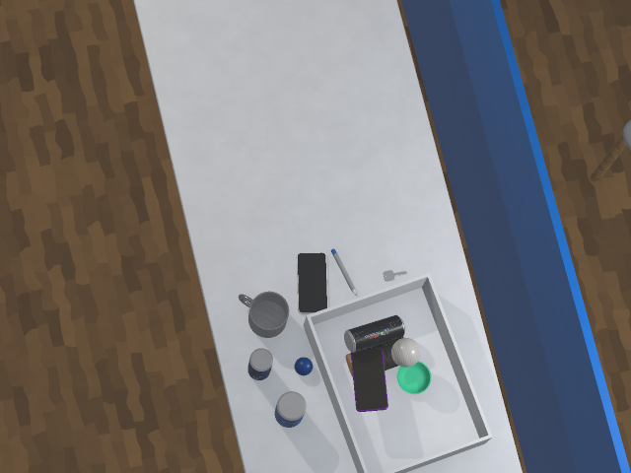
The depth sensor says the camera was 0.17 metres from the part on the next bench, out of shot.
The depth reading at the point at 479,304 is 5.53 metres.
